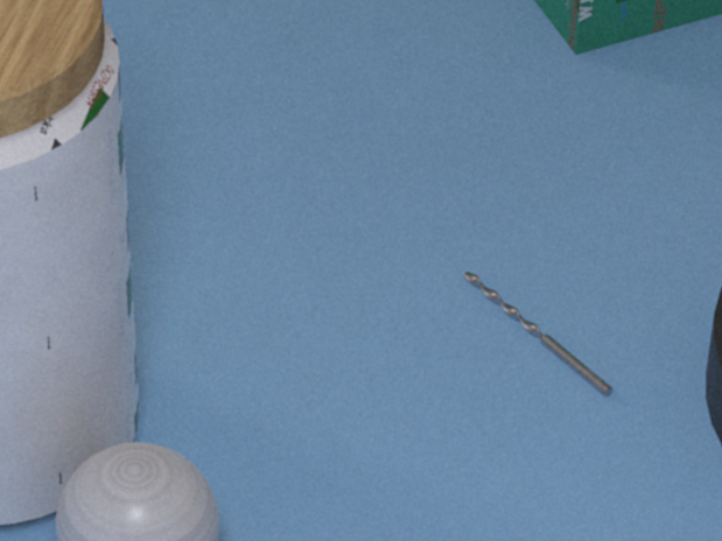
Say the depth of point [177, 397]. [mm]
~816 millimeters
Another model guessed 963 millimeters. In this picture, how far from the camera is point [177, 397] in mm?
~816 millimeters
